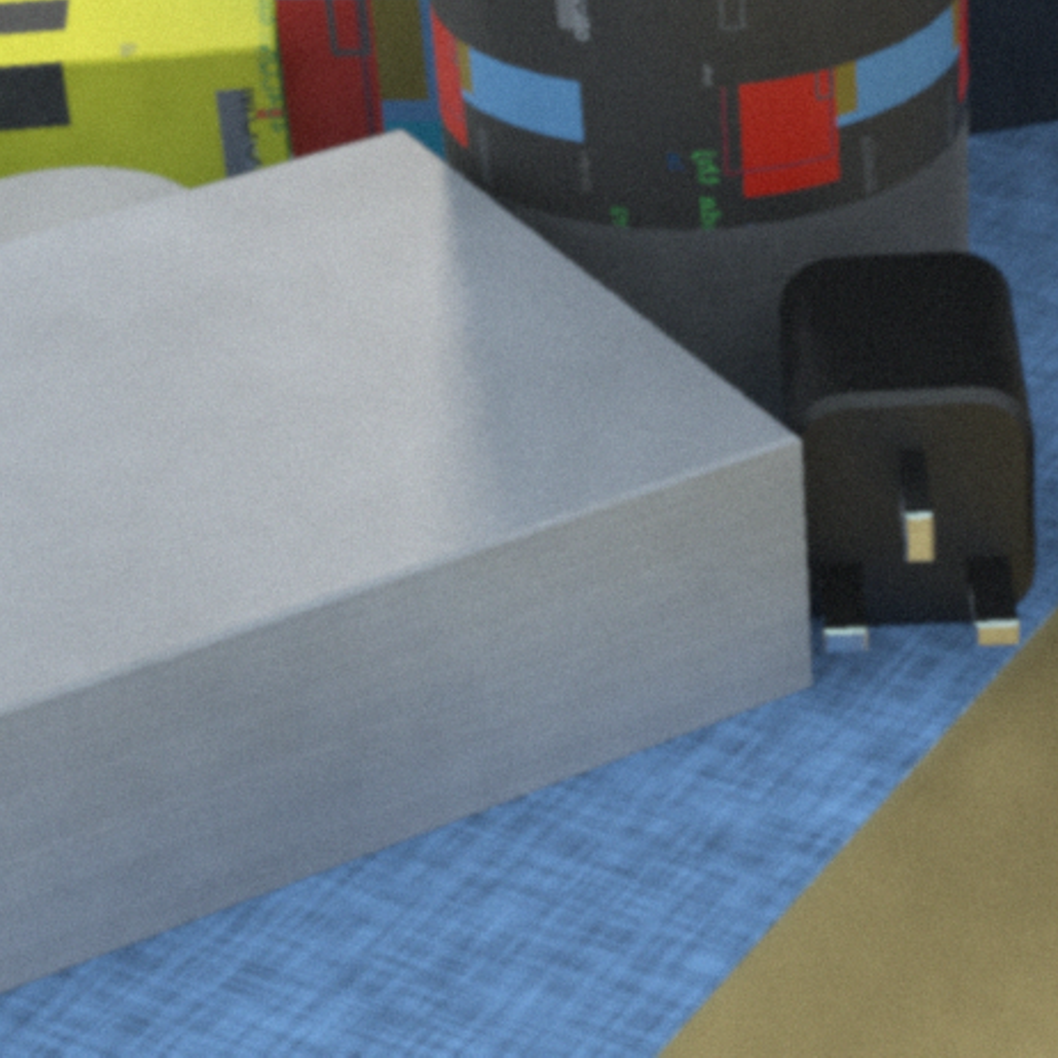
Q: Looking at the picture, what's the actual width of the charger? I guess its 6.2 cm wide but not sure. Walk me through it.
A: Depth ≈ 55.5 cm
Edges: (801, 456), (1034, 444)
Span in the image = √((1034 − 801)² + (456 − 444)²) = 233 px
Focal length ≈ 3790 px
True span = depth × span in the image ÷ focal length = 55.5 × 233 ÷ 3790 = 3.4 cm
